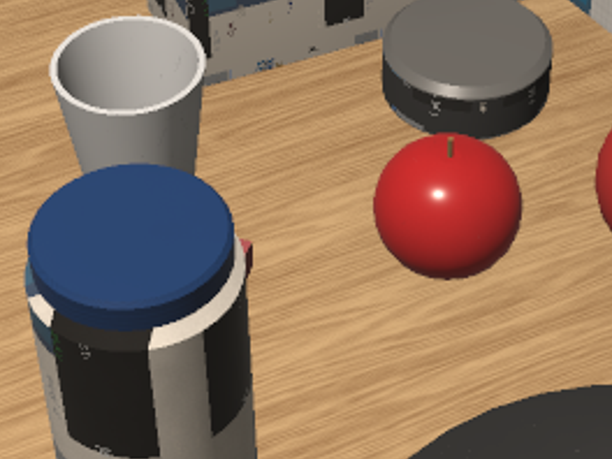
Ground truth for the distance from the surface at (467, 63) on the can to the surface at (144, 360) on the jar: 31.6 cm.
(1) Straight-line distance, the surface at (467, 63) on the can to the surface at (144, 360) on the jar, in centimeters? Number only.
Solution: 31.6
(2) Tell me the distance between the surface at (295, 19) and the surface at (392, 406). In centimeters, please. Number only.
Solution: 23.8
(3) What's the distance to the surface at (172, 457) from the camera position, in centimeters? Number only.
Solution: 69.9
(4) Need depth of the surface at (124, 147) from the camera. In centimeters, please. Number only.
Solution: 84.1
